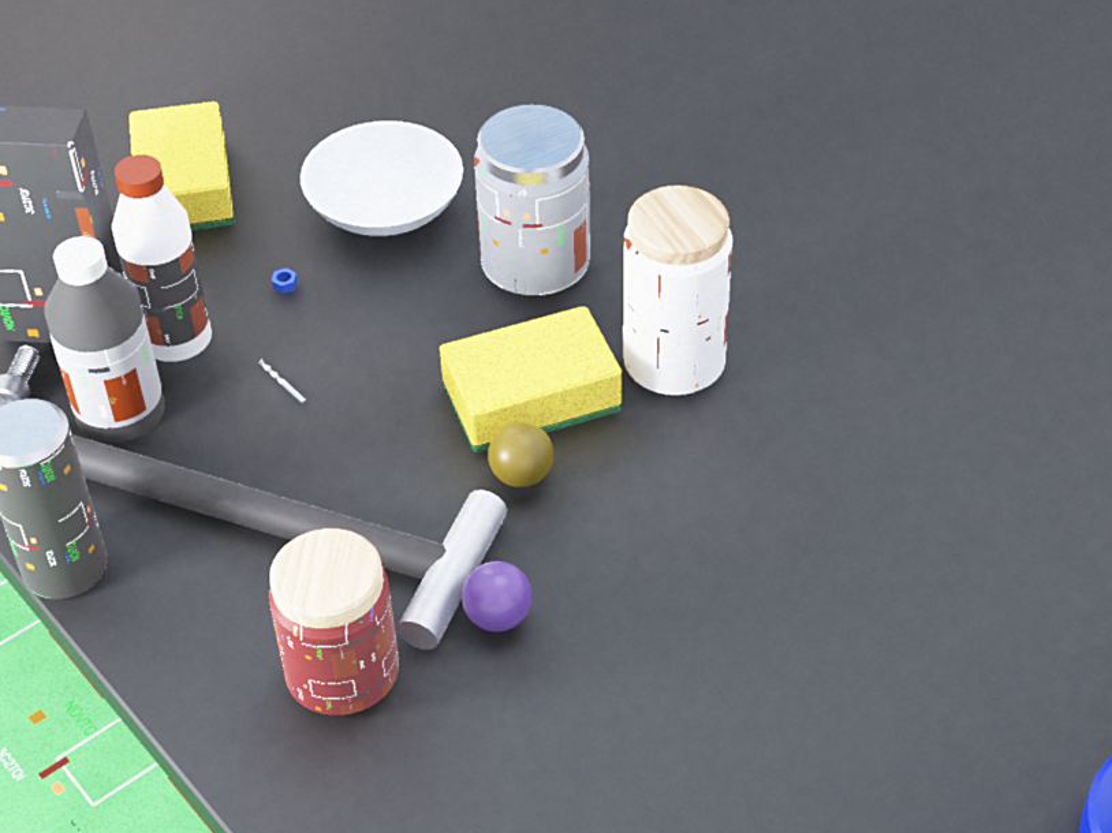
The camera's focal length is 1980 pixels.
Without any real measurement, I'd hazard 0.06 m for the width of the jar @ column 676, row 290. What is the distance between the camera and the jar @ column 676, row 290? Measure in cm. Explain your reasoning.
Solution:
Actual span ≈ 6.9 cm
Opposite edges: (624, 290), (728, 290)
Span in the image = 728 − 624 = 104 px
Depth = focal length × actual span ÷ span in the image = 1980 × 6.9 ÷ 104 = 131.4 cm
